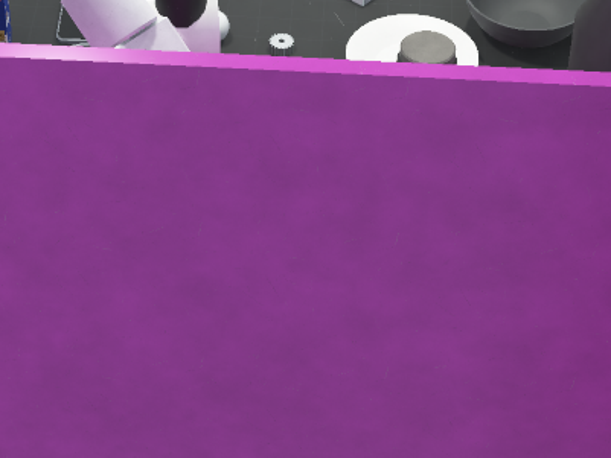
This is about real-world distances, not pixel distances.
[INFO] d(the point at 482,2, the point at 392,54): 0.5 ft
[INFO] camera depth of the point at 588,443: 7.1 ft
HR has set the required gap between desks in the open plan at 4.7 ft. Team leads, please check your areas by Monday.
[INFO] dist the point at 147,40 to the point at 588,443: 2 ft
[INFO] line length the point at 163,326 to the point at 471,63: 2.3 ft
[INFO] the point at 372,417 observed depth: 7 ft
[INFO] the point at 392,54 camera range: 8.5 ft
